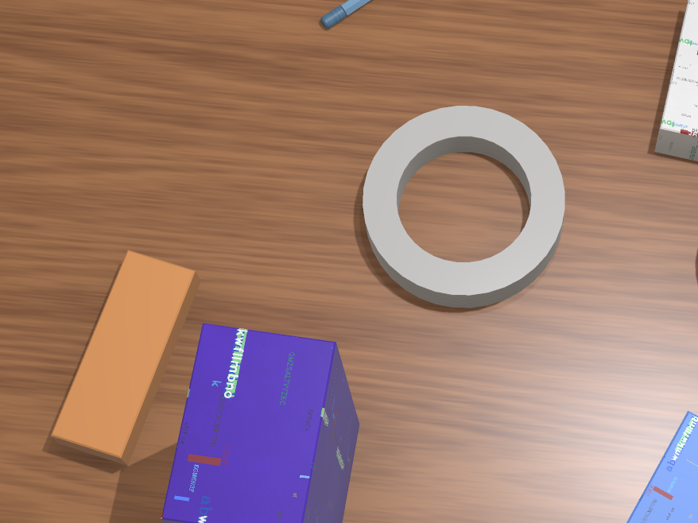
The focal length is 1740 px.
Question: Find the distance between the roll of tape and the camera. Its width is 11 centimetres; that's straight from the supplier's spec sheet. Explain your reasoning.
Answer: True size: about 11.0 cm (as stated)
Edges: (363, 206), (564, 206)
Size in pixels = 564 - 363 = 201 px
Distance = focal length * true size / size in pixels = 1740 * 11.0 / 201 = 95.2 cm
